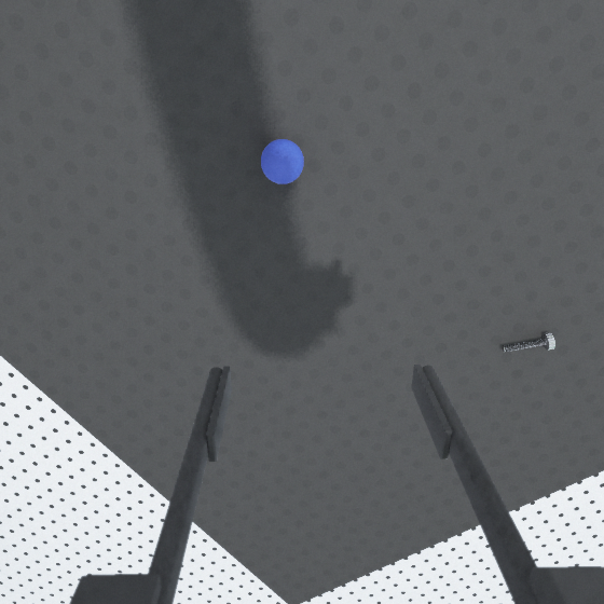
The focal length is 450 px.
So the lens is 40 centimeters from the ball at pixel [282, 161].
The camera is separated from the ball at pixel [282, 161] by 40 centimeters.
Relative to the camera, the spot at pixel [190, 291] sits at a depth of 49.9 centimeters.
